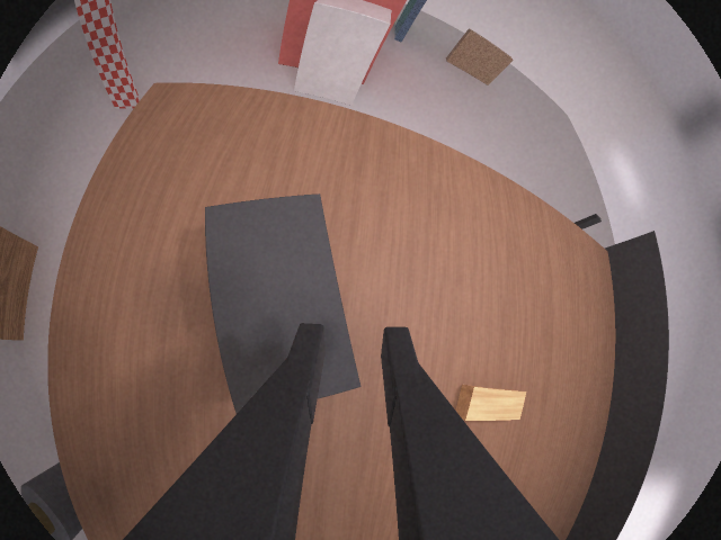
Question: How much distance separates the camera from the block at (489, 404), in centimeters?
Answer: About 20.8 cm

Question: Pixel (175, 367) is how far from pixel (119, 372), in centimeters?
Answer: About 5.8 cm

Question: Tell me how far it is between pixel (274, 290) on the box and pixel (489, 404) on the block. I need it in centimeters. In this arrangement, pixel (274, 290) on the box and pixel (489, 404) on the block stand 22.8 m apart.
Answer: About 22.8 cm, going by the photo. Is 22.8 m a typo?

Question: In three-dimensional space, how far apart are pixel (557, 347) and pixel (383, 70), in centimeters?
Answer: About 201.2 cm

